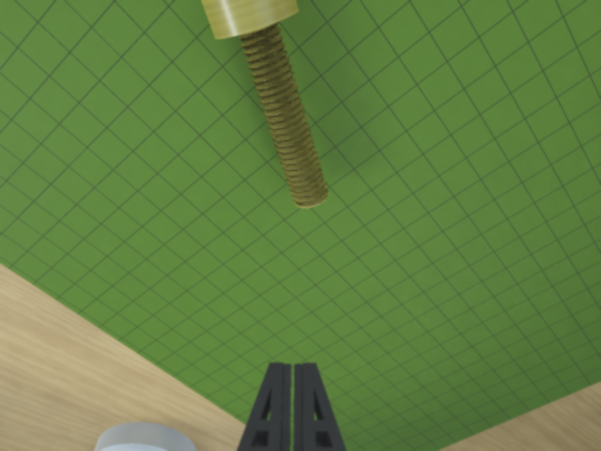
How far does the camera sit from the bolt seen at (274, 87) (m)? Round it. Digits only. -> 0.19
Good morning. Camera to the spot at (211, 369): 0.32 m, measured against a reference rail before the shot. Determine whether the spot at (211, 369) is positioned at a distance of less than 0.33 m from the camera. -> Yes.
